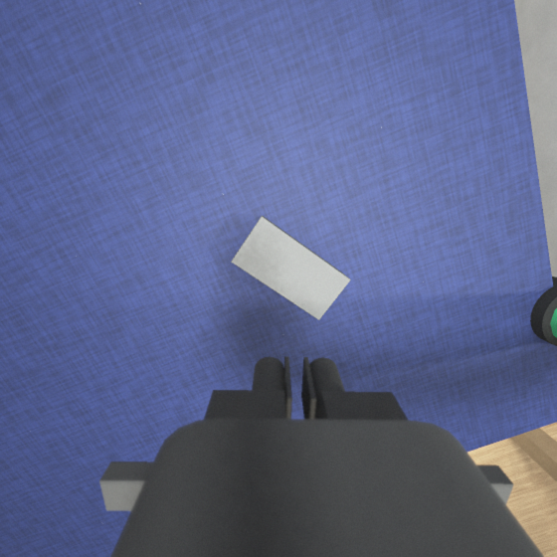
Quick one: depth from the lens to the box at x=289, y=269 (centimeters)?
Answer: 31.2
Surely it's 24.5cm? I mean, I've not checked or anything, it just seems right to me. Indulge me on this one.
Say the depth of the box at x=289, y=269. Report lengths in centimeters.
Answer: 31.2
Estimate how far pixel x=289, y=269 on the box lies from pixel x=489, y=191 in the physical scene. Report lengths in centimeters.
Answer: 26.6
